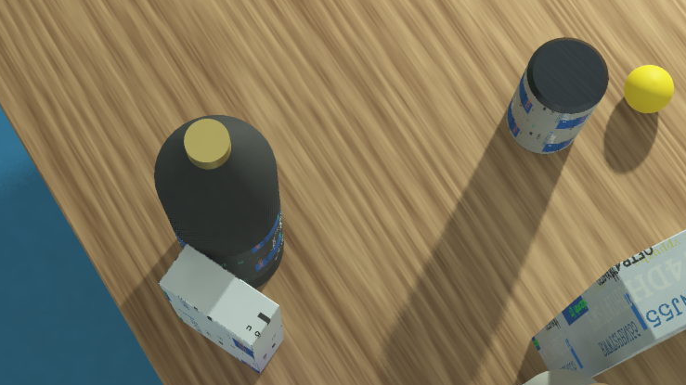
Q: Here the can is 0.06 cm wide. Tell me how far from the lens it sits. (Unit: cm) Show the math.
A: 0.06 cm can't be right, so I'll go by the picture.
Real size ≈ 6.3 cm
Opposite edges: (524, 74), (589, 117)
Apparent size = √((589 − 524)² + (117 − 74)²) = 78 px
Focal length ≈ 1270 px
Distance from the camera = focal length × real size / apparent size = 1270 × 6.3 / 78 = 102.6 cm
